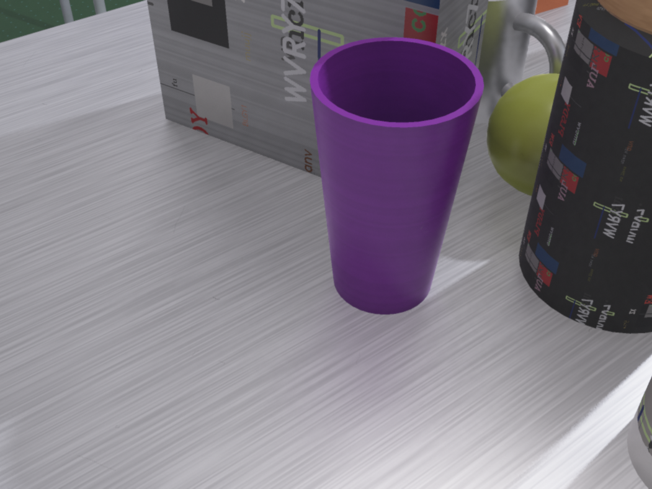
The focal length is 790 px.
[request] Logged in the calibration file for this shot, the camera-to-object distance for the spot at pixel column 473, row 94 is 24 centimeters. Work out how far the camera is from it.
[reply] 24 centimeters
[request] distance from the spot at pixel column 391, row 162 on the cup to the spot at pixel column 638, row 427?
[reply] 11 centimeters
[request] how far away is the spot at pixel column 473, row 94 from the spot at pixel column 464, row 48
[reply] 7.6 centimeters
